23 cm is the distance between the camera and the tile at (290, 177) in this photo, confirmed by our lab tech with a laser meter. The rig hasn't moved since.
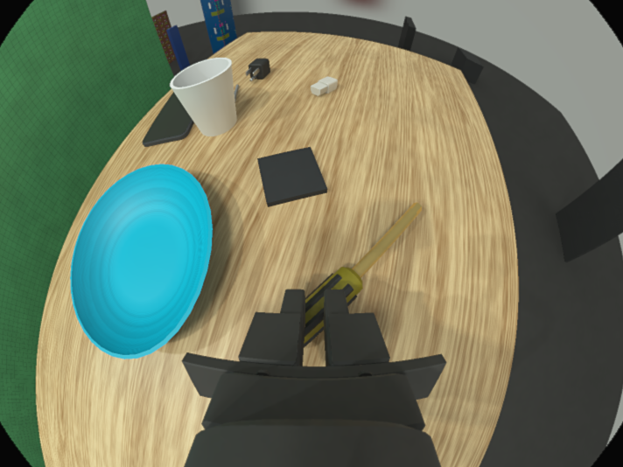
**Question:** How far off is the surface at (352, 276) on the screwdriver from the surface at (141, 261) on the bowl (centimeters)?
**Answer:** 21.5

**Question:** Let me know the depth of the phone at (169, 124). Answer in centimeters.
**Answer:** 27.4

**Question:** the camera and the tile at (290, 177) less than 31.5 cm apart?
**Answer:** yes

